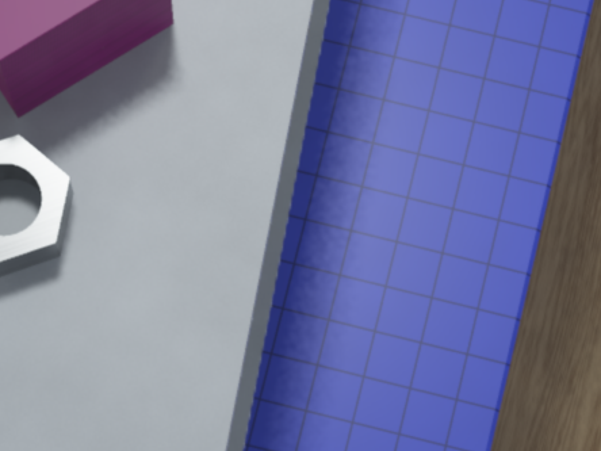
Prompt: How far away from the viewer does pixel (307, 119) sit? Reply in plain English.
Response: Relative to the camera, pixel (307, 119) sits at a depth of 98.8 cm.

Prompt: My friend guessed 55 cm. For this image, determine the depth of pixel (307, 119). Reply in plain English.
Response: The camera is separated from pixel (307, 119) by 98.8 cm.

